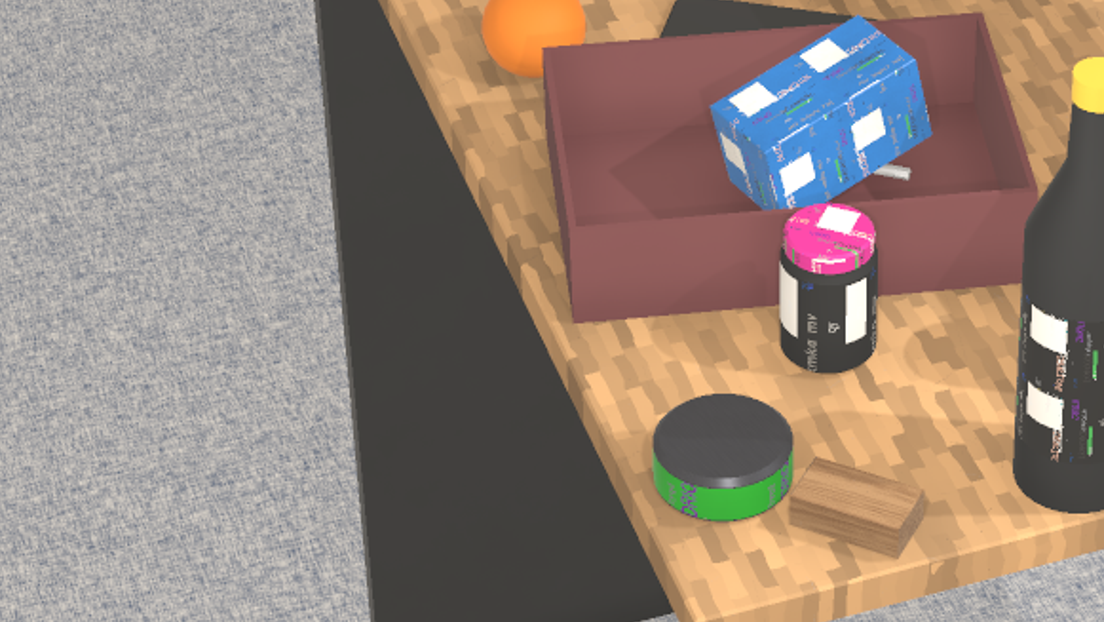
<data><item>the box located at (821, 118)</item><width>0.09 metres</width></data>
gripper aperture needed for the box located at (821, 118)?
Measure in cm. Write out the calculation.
Actual size = 9.0 cm (as stated)
There's nothing to calculate: the width is 9.0 cm.
